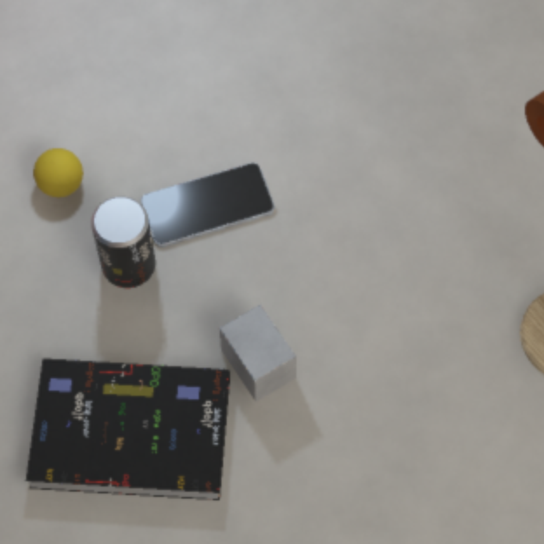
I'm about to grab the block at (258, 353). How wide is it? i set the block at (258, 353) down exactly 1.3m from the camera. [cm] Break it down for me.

Depth = 130.0 cm (your figure)
Opposite edges: (234, 369), (281, 337)
Apparent size = √((281 - 234)² + (369 - 337)²) = 57 px
Focal length ≈ 1610 px
True size = depth × apparent size / focal length = 130.0 × 57 / 1610 = 4.6 cm
